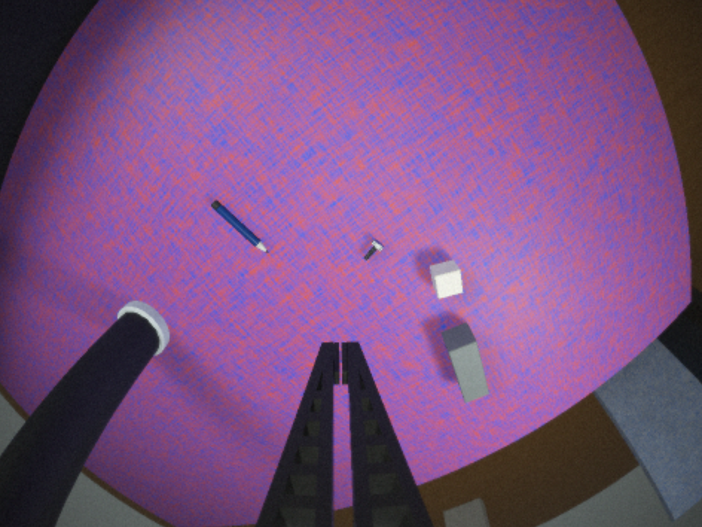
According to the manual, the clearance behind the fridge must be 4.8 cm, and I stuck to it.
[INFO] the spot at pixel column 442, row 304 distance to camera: 39.4 cm
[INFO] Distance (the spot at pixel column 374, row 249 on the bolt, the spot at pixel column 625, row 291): 43.1 cm
